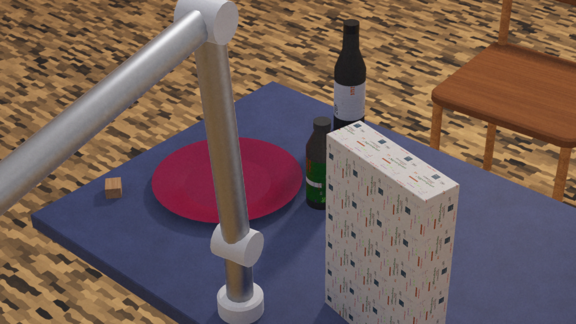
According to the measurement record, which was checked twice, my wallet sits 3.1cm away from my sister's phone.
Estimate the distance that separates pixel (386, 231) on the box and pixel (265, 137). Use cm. 64
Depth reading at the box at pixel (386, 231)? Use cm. 122.7
